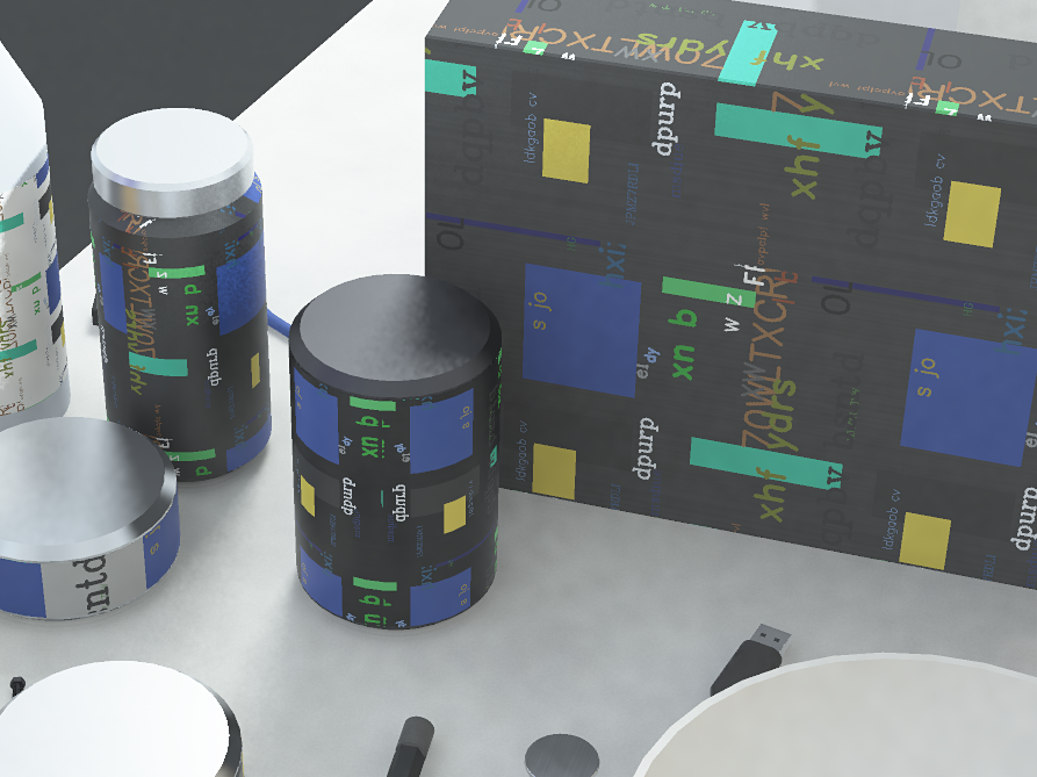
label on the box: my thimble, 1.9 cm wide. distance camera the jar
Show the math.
True size ~ 6.3 cm
Edges: (97, 298), (265, 290)
Apparent size = sqrt((265 - 97)**2 + (298 - 290)**2) = 168 px
Focal length ~ 2530 px
Distance from the camera = focal length * true size / apparent size = 2530 * 6.3 / 168 = 94.9 cm
